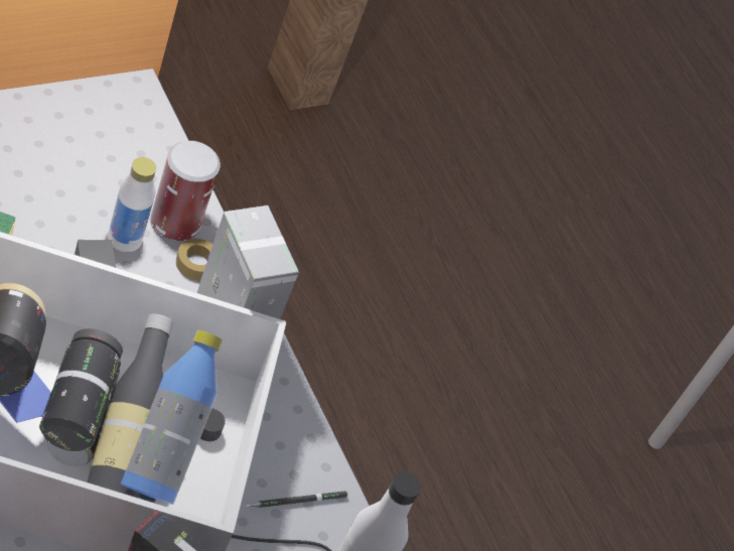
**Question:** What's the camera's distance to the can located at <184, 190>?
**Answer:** ~2.18 m

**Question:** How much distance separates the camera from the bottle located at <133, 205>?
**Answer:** ~2.16 m

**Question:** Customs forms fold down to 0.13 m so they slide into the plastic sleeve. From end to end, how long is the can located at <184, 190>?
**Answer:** ~0.13 m

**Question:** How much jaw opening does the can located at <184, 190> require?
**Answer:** ~0.06 m

